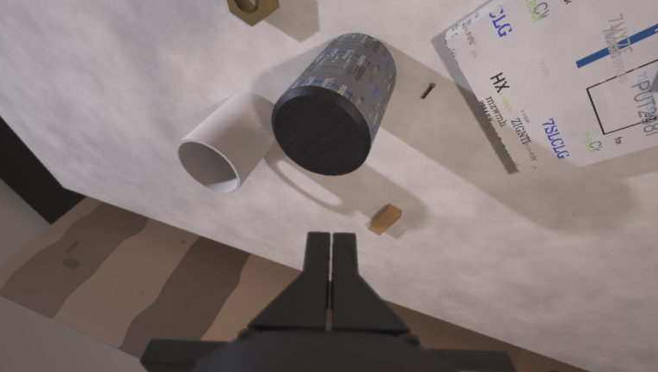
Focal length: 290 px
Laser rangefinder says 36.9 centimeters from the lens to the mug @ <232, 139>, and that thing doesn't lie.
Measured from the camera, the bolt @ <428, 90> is 34.1 centimeters away.
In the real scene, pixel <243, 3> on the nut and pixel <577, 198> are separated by 48.2 centimeters, point to point.
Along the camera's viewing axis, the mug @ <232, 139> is 36.9 centimeters out.
